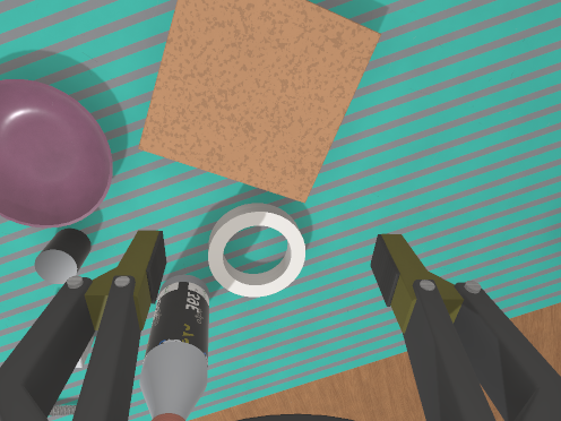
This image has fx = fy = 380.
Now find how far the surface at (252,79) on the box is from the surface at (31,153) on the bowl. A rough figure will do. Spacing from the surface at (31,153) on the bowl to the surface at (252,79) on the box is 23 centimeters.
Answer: 23 centimeters.
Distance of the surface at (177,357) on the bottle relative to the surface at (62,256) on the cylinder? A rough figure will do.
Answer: 15 centimeters.
